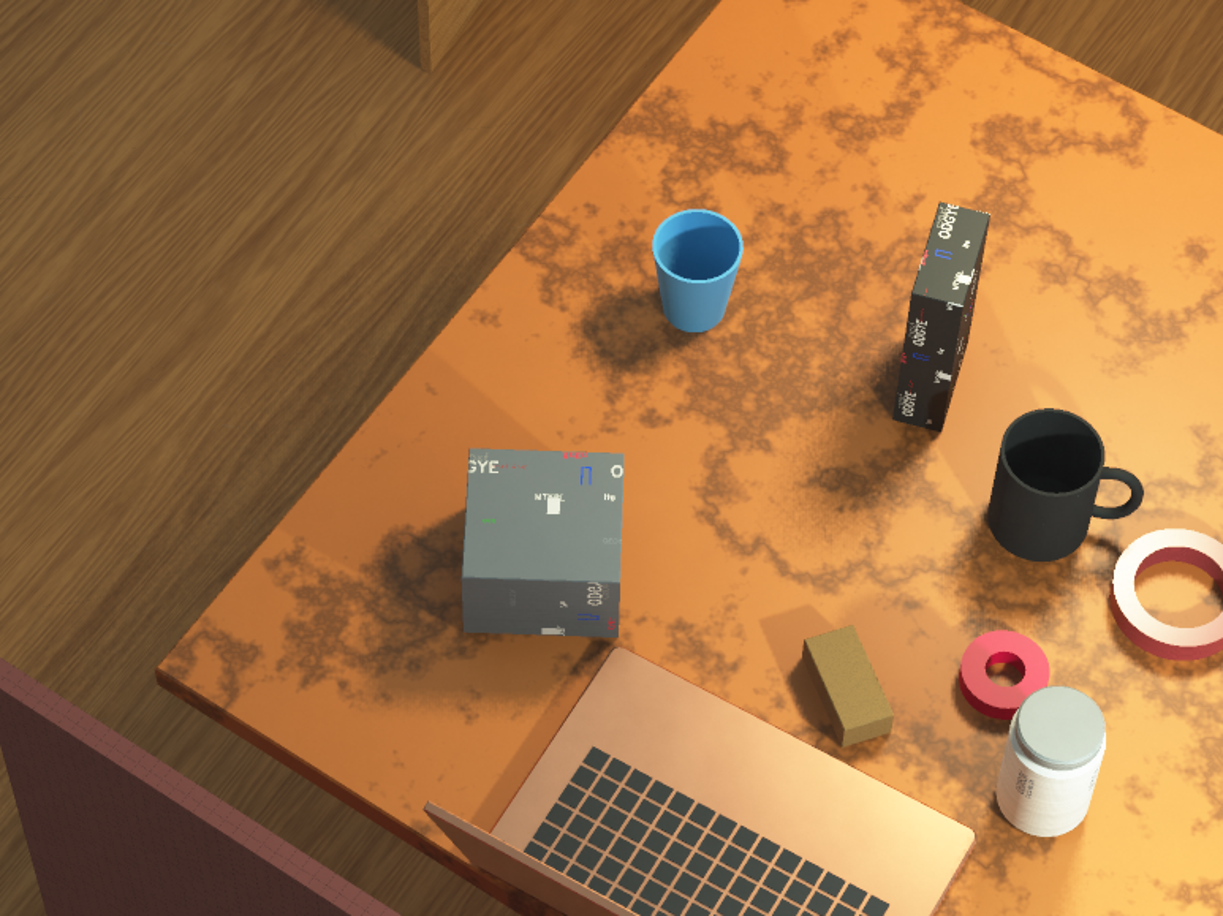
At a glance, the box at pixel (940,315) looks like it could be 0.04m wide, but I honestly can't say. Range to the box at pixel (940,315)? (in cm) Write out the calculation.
Actual span ≈ 5.0 cm
Edge pixels: (908, 311), (970, 322)
Span in the image = √((970 − 908)² + (322 − 311)²) = 63 px
Focal length ≈ 3590 px
Distance from the camera = focal length × actual span / span in the image = 3590 × 5.0 / 63 = 284.9 cm
